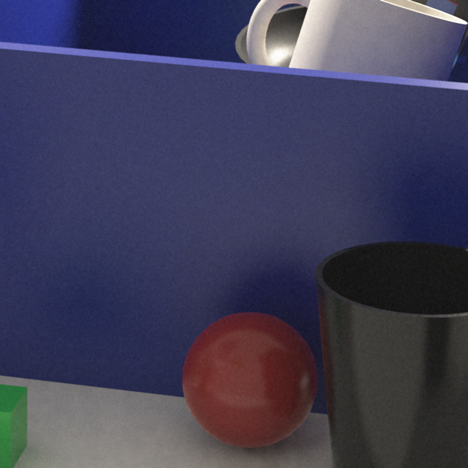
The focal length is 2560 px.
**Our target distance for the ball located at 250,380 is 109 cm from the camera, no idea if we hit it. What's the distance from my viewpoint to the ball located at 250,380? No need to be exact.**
About 117 cm

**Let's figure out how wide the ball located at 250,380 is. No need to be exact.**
About 6 cm

